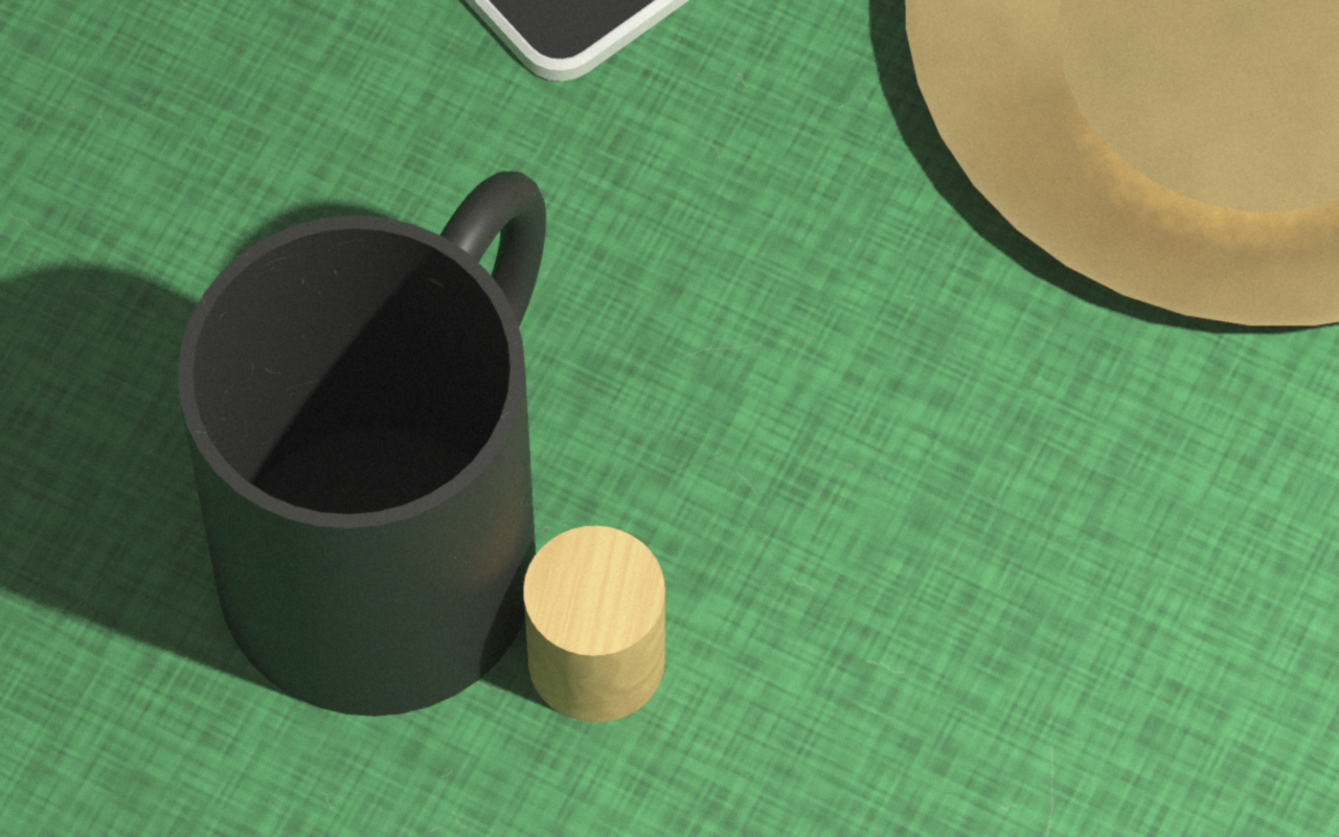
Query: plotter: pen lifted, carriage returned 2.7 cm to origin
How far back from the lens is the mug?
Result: About 116.3 cm
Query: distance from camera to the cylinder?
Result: About 110.9 cm
